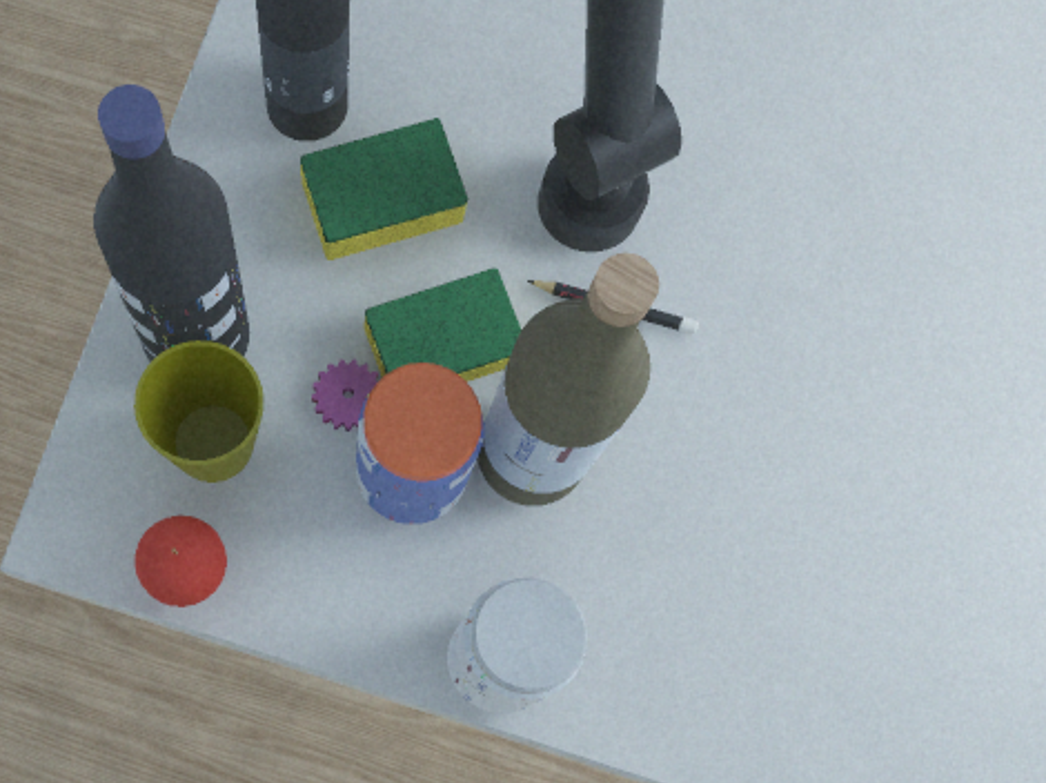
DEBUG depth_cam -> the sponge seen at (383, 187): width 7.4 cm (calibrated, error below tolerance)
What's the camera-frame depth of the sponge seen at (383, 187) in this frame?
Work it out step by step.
Actual span: about 7.4 cm (as stated)
Edge pixels: (369, 136), (398, 239)
Apparent span = sqrt((398 - 369)^2 + (239 - 136)^2) = 107 px
Focal length: about 1310 px
Depth = focal length * actual span / apparent span = 1310 * 7.4 / 107 = 90.6 cm
